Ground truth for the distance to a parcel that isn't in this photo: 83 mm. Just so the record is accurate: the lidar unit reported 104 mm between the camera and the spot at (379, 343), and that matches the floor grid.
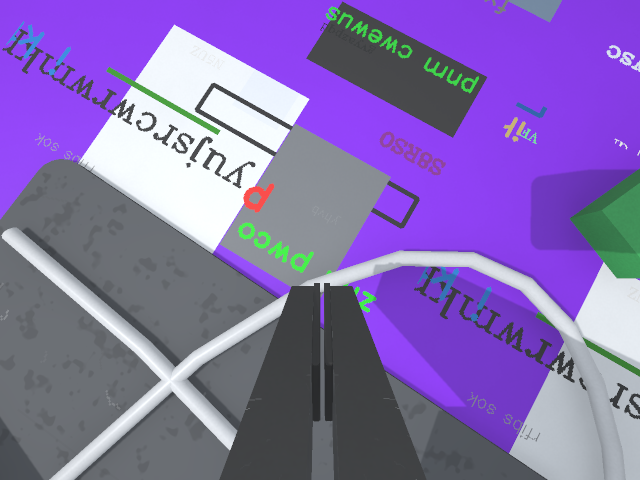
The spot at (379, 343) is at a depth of 104 mm.
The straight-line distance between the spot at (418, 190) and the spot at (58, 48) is 133 mm.
